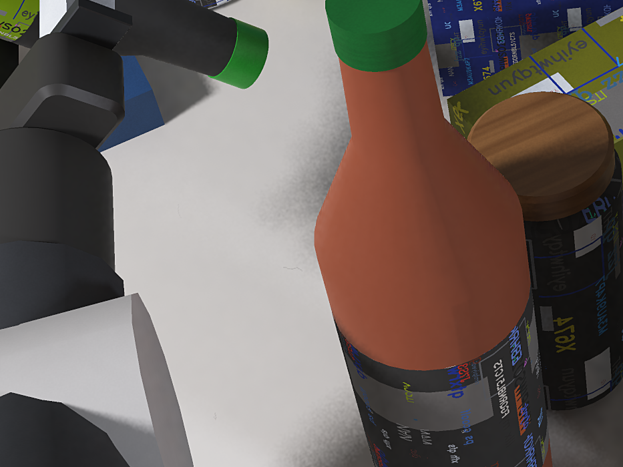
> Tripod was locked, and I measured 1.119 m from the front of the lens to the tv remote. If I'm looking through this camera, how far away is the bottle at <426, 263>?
About 0.59 m from the camera.
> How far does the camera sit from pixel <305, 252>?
Close to 0.864 m.
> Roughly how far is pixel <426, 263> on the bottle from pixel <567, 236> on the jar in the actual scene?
Around 0.107 m, point to point.
